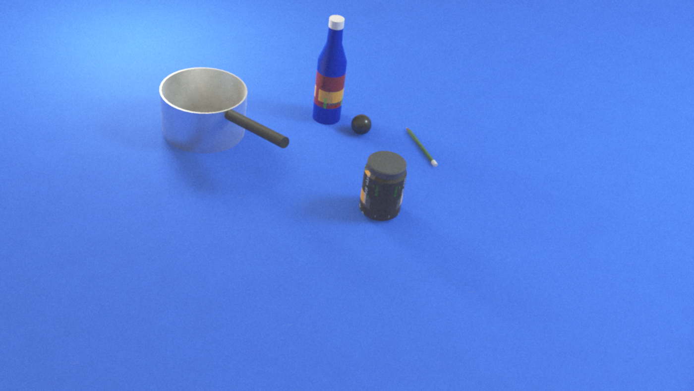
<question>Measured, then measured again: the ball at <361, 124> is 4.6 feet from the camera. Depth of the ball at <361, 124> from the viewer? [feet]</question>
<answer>4.6 feet</answer>
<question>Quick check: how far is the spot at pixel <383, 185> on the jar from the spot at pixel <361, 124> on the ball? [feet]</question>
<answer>0.7 feet</answer>
